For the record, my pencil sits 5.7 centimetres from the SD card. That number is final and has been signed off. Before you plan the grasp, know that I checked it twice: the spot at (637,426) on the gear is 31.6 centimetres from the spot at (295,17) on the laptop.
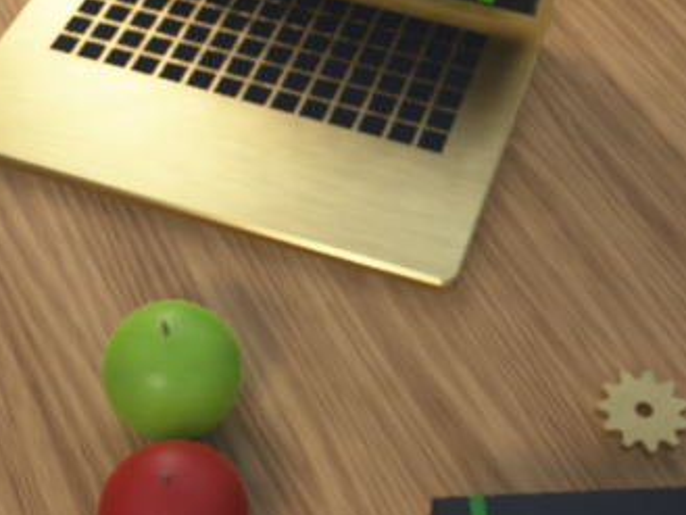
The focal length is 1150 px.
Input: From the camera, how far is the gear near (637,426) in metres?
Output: 0.527
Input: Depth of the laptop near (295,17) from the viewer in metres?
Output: 0.684
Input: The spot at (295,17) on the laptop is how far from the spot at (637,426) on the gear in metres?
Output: 0.316
